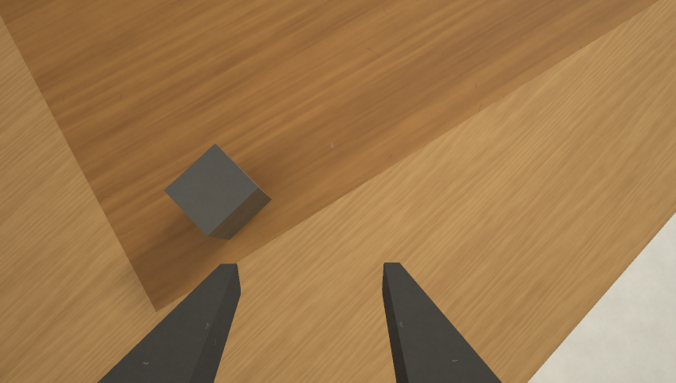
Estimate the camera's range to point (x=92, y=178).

The depth is 25.6 centimeters.

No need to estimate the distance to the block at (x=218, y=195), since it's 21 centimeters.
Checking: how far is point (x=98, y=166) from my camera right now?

It's 25.8 centimeters away.

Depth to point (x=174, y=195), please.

The depth is 21 centimeters.

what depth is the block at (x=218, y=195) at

From what you told me, 21 centimeters.

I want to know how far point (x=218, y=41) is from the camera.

27.3 centimeters.

